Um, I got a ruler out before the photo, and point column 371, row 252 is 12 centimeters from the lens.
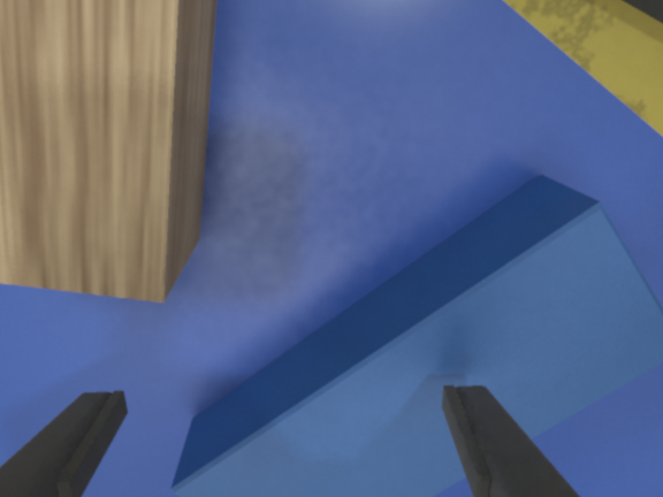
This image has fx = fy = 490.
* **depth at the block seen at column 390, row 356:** 10.1 centimeters
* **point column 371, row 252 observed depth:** 12 centimeters
